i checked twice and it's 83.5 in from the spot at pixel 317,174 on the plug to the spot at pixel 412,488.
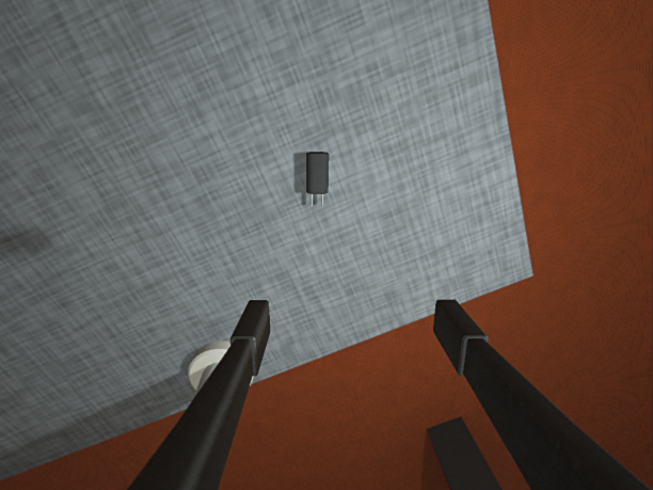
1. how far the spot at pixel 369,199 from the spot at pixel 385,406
56.8 in
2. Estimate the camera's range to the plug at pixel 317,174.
16.8 in
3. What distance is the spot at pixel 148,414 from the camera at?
23 in
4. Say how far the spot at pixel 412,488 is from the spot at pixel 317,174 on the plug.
83.5 in
